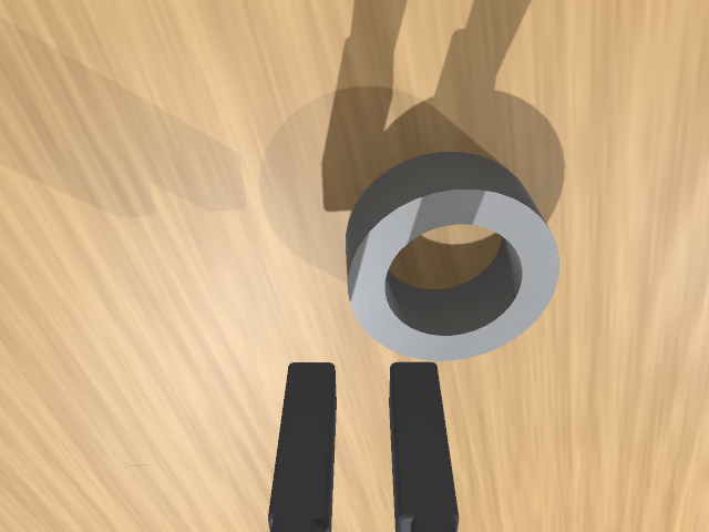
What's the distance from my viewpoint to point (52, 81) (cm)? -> 12.9
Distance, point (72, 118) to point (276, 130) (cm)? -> 4.5
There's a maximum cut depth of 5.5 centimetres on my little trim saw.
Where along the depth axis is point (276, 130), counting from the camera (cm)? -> 13.7
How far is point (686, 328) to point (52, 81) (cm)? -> 17.8
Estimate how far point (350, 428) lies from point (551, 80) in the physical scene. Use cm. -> 12.1
